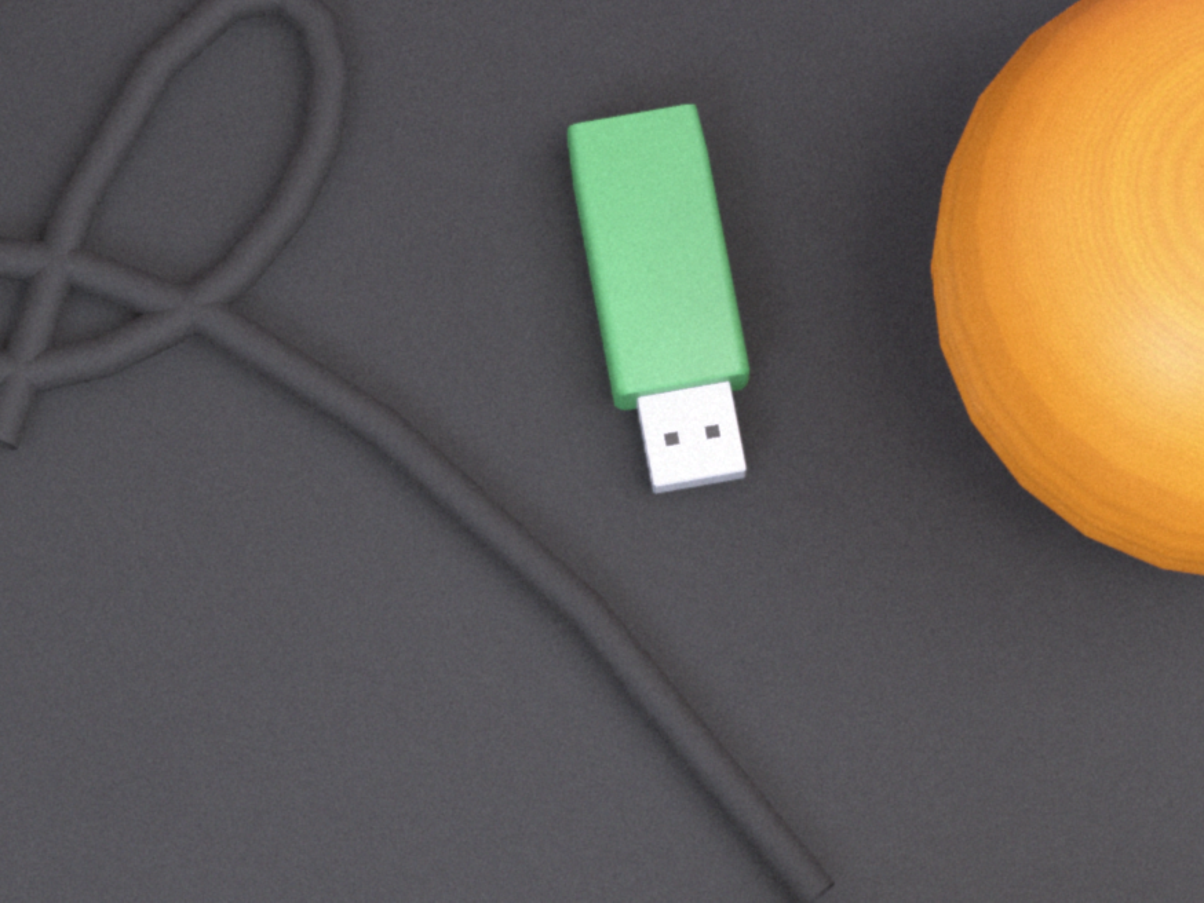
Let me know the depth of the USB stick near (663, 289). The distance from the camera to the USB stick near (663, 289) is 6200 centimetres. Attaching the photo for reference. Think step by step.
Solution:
6200 centimetres can't be right, so I'll go by the picture.
Real size ≈ 4.9 cm
Endpoints: (630, 115), (700, 485)
Size in pixels = √((700 - 630)² + (485 - 115)²) = 377 px
Focal length ≈ 5940 px
Distance = focal length × real size / size in pixels = 5940 × 4.9 / 377 = 77.2 cm
